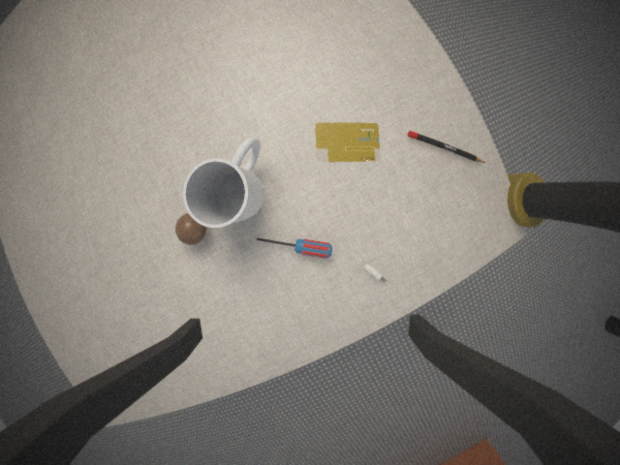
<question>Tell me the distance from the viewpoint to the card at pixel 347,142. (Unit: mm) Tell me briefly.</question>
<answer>Roughly 362 mm.</answer>
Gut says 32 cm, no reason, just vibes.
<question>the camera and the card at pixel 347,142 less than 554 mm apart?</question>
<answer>yes</answer>
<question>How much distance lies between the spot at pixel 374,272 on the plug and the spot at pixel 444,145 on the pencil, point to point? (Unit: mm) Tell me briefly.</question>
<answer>Roughly 204 mm in a straight line.</answer>
